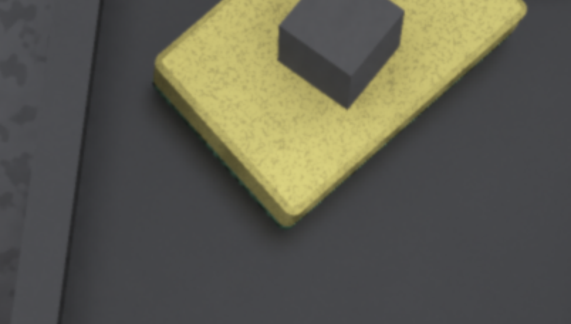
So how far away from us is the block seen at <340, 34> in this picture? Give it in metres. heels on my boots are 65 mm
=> The distance between the lens and the block seen at <340, 34> is 0.753 m.
